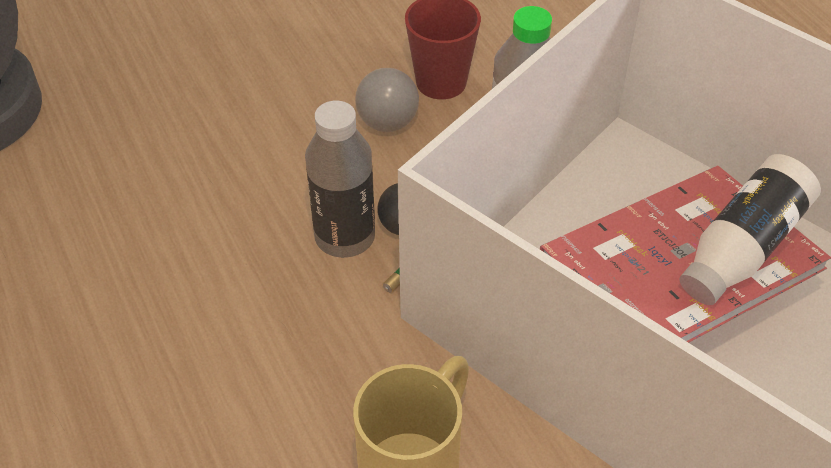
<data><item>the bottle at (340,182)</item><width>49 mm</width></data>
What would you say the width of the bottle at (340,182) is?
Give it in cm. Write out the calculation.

Actual size ≈ 4.9 cm, as given
Answer: 4.9 cm
